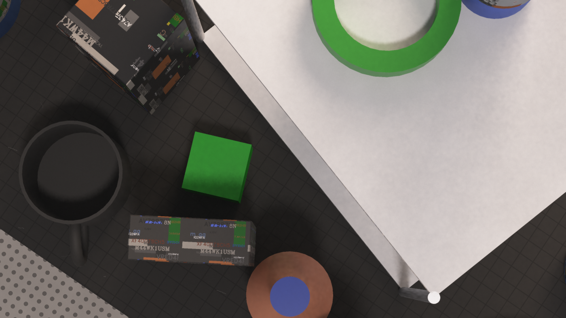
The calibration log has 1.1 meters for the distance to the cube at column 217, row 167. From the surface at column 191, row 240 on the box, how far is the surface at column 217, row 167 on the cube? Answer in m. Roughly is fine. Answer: 0.13 meters
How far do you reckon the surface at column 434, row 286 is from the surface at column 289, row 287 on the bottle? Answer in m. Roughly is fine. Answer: 0.1 meters
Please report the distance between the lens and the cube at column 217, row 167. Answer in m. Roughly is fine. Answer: 1.1 meters
